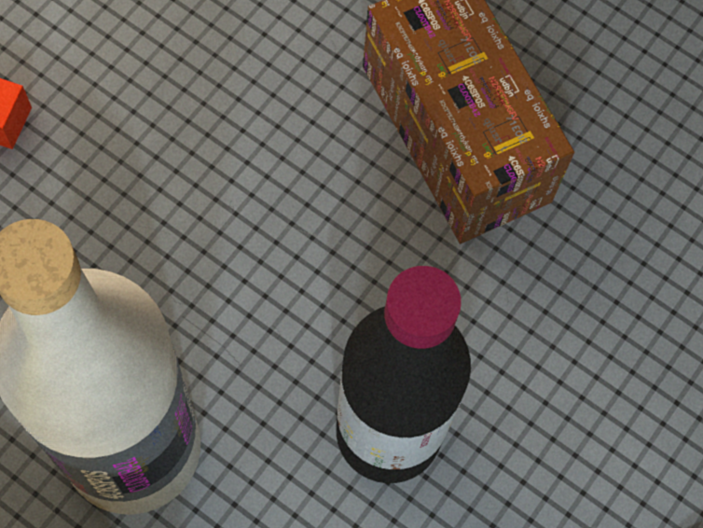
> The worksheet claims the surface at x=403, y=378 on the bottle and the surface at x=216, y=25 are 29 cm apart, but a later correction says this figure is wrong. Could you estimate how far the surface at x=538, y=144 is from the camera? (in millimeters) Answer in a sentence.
The surface at x=538, y=144 is at a depth of 741 mm.
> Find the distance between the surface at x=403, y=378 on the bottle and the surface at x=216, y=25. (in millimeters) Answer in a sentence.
The vector from the surface at x=403, y=378 on the bottle to the surface at x=216, y=25 has a length of 339 mm.
